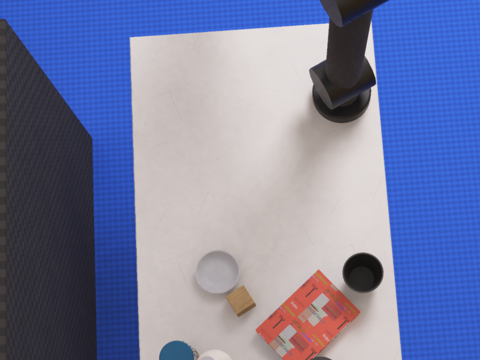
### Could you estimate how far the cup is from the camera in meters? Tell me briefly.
Close to 2.05 metres.

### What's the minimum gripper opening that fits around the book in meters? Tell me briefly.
Probably around 0.12 metres.

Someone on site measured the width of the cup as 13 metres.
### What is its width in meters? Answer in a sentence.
Roughly 0.08 metres. The 13 metres figure must have the wrong number or unit.

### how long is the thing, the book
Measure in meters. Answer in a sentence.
I'd say 0.18 metres.

